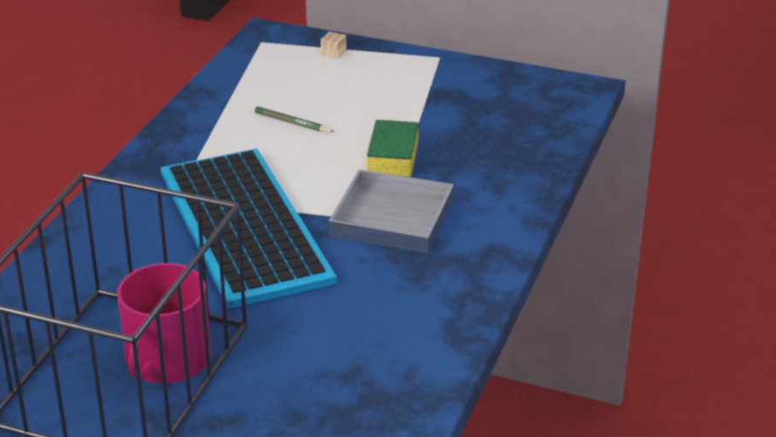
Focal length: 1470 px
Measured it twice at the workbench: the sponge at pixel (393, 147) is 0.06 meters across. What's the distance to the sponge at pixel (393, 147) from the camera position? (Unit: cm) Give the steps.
Actual size ~ 6.0 cm (from the question)
Endpoints: (369, 142), (416, 150)
Size in the image = sqrt((416 - 369)**2 + (150 - 142)**2) = 48 px
Distance from the camera = focal length * actual size / size in the image = 1470 * 6.0 / 48 = 183.8 cm
